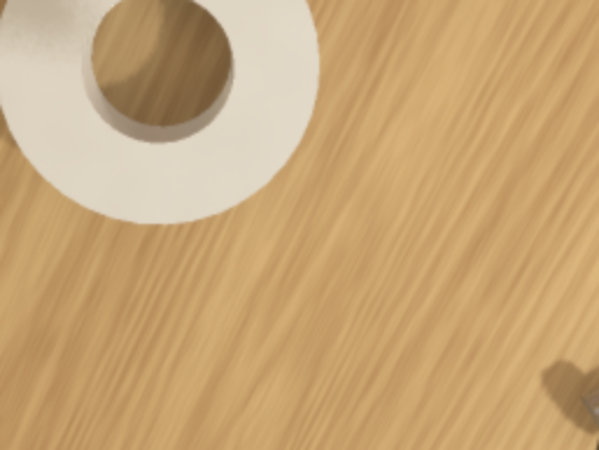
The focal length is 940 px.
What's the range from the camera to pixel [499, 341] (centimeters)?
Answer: Roughly 24.1 cm.
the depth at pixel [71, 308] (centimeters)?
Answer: Roughly 22.7 cm.
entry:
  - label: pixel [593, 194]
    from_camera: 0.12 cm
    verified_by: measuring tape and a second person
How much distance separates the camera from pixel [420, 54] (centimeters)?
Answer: Roughly 21.8 cm.
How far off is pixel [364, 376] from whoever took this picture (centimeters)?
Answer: Roughly 24 cm.
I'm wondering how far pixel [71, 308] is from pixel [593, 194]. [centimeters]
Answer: Roughly 12.8 cm.
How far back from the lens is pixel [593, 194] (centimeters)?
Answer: Roughly 23.3 cm. The 0.12 cm figure must have the wrong number or unit.
